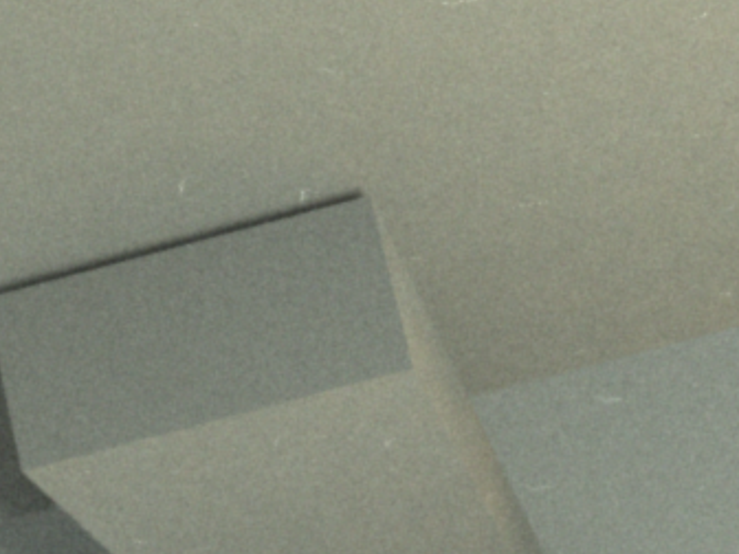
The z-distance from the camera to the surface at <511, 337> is 64.9 cm.
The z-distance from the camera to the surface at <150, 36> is 47 cm.
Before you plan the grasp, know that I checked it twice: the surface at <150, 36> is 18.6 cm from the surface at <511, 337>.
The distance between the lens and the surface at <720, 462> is 79.2 cm.
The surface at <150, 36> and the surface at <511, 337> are 18.6 cm apart.
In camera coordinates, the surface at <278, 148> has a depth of 51.3 cm.
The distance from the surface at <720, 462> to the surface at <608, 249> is 20 cm.
